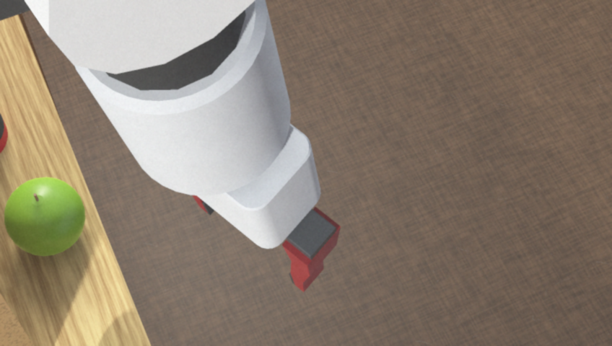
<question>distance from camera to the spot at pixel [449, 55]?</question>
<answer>approx. 197.5 centimeters</answer>
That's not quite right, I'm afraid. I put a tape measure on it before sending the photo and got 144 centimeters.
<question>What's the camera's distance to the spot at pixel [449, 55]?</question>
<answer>144 centimeters</answer>
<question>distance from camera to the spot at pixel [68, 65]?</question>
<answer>approx. 142.2 centimeters</answer>
